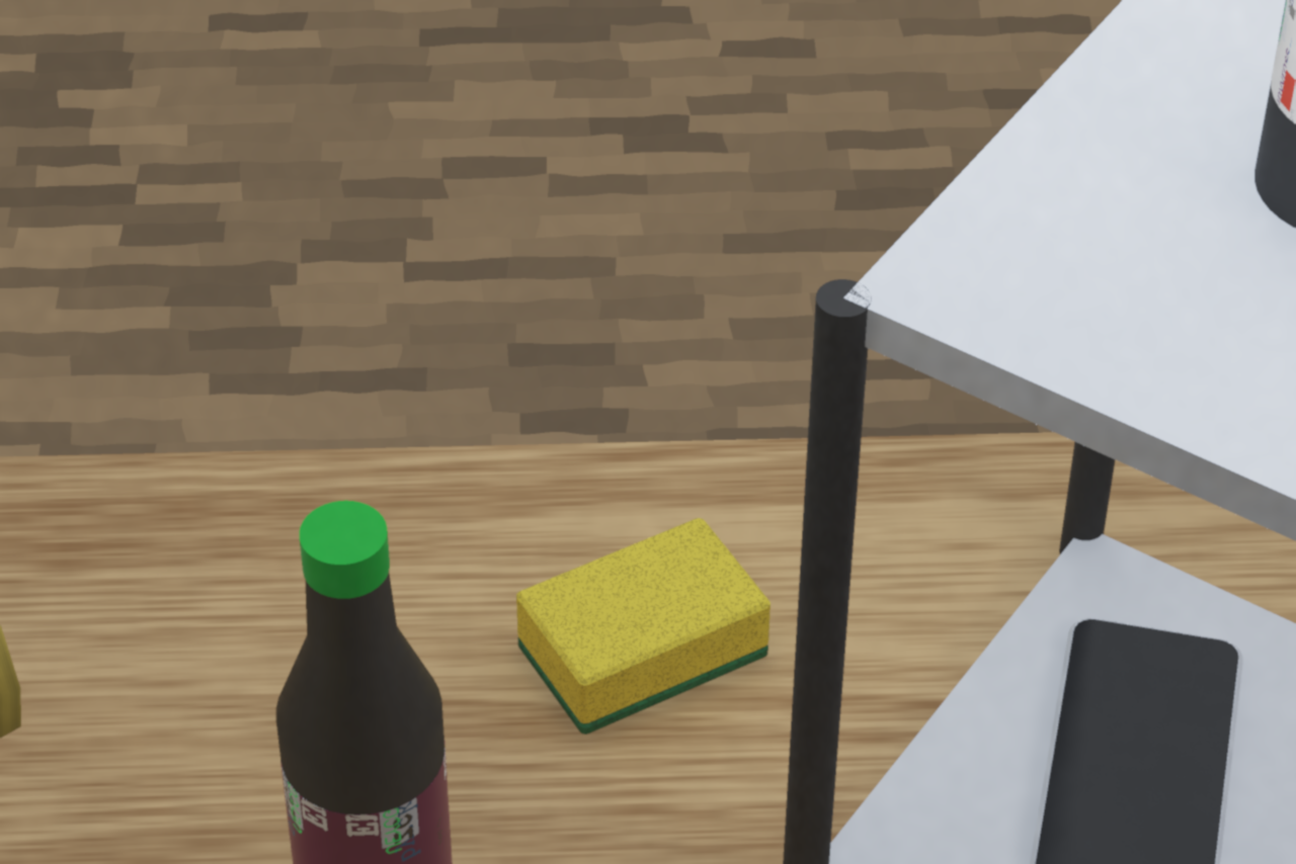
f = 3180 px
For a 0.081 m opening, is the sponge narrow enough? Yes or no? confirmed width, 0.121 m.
no
